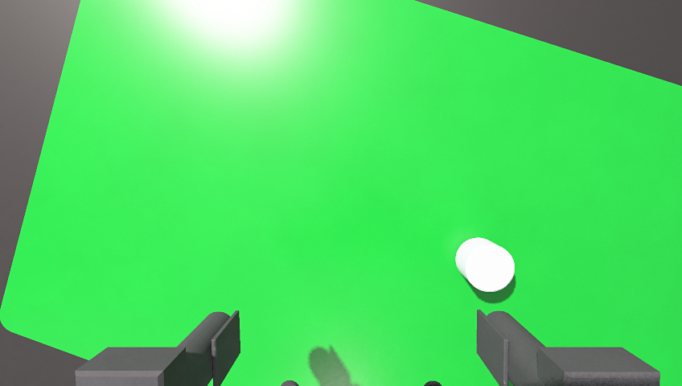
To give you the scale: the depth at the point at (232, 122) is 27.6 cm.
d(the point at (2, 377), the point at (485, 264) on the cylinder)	43.2 cm
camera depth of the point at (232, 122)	27.6 cm
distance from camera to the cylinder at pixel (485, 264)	24.4 cm
